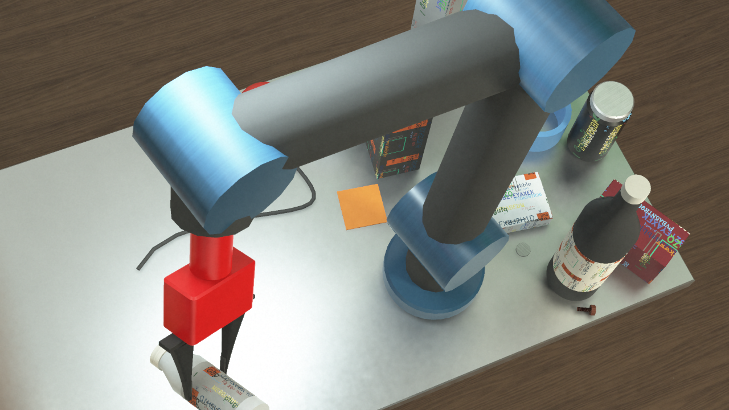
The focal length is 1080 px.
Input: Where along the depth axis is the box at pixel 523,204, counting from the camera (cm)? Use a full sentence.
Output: The camera depth at the box at pixel 523,204 is 150.8 centimeters.
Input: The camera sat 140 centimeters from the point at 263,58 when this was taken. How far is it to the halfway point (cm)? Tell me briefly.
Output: That would be 70 centimeters.
